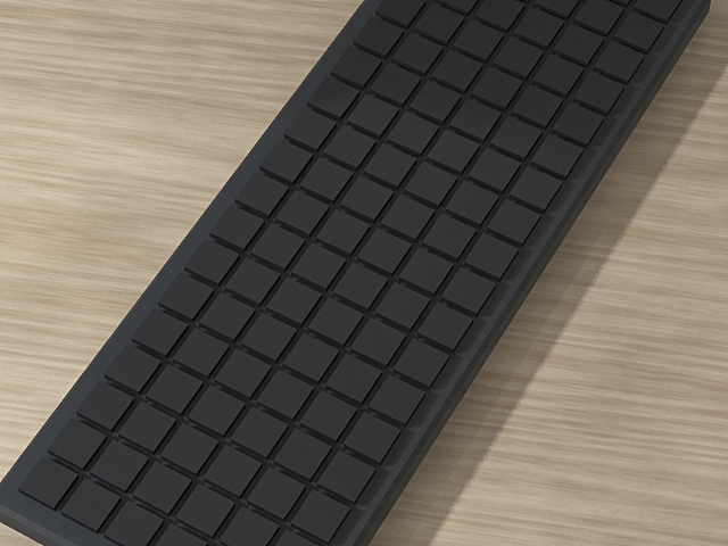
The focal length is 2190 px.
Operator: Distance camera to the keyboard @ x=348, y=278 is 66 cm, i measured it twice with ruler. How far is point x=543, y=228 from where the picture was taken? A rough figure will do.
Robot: 67 cm
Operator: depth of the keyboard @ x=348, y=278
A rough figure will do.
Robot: 66 cm
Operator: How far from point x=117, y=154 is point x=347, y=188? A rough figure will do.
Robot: 8 cm
